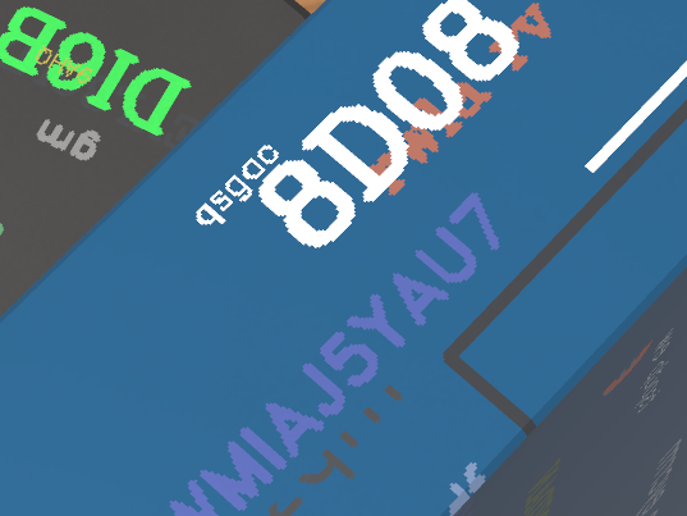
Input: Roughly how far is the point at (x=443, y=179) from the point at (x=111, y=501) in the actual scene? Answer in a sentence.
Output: The distance is about 49 millimeters.
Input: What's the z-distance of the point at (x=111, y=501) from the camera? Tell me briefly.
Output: Estimated at 284 millimeters.
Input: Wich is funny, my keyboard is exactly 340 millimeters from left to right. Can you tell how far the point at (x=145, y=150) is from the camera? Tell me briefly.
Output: Close to 460 millimeters.
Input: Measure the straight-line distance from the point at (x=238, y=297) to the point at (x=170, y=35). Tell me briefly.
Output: Roughly 181 millimeters.
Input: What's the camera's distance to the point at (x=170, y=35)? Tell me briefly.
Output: Somewhere near 467 millimeters.
